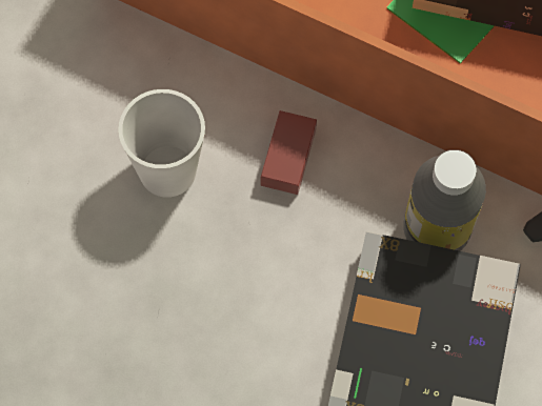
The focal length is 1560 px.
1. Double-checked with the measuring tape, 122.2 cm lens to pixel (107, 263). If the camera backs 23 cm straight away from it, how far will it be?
145.2 cm.
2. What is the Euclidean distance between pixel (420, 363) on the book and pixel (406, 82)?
Roughly 21.3 cm.
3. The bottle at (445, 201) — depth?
Roughly 113.9 cm.
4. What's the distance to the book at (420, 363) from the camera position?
Roughly 116.4 cm.
